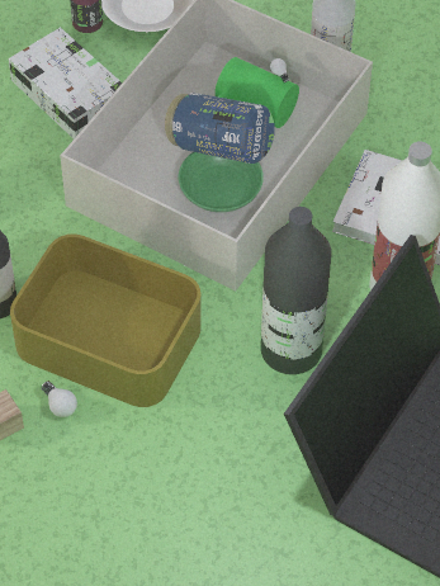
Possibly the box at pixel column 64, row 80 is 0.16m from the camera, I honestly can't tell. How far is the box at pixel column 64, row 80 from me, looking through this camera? 2.68m
